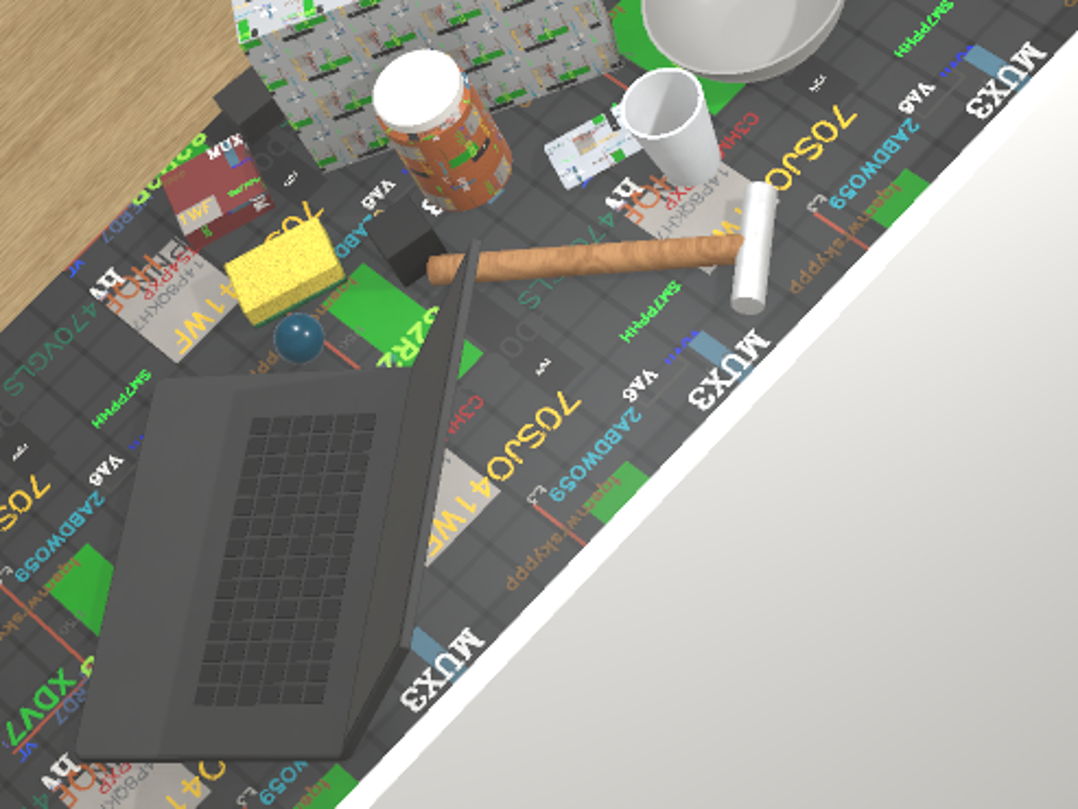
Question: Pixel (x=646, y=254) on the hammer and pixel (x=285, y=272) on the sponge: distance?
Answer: It comes to 0.32 meters.

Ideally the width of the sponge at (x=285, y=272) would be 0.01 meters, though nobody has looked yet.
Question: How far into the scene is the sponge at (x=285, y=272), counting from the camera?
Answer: The sponge at (x=285, y=272) sits about 3.27 meters away.

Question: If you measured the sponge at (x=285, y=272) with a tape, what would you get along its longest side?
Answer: About 0.09 meters.

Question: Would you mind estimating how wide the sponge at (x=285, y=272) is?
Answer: My estimate is 0.06 meters.

